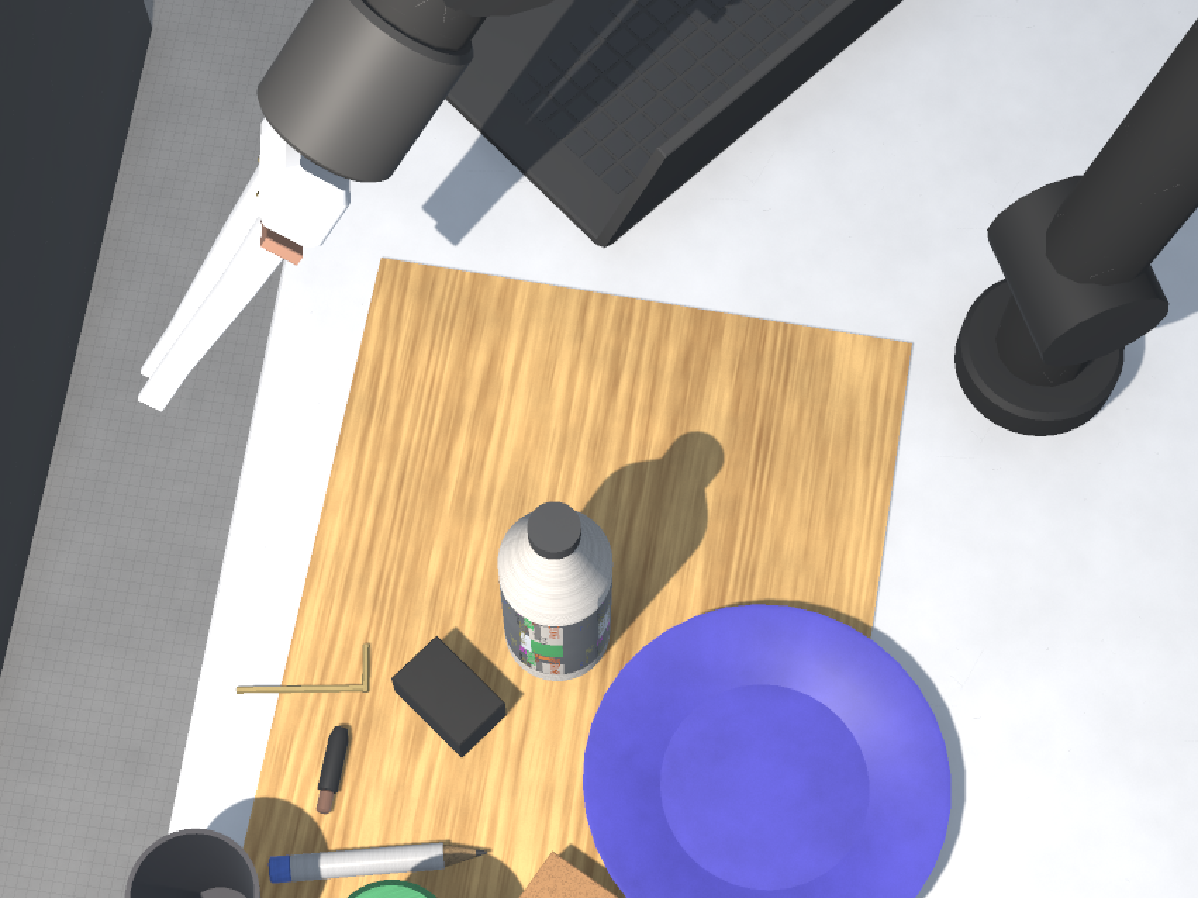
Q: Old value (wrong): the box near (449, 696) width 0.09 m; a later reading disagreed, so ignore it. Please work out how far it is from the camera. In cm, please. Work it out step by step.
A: Actual size ≈ 4.2 cm
Edges: (425, 720), (473, 671)
Size in pixels = √((473 - 425)² + (720 - 671)²) = 69 px
Focal length ≈ 2310 px
Depth = focal length · actual size / size in pixels = 2310 · 4.2 / 69 = 140.6 cm
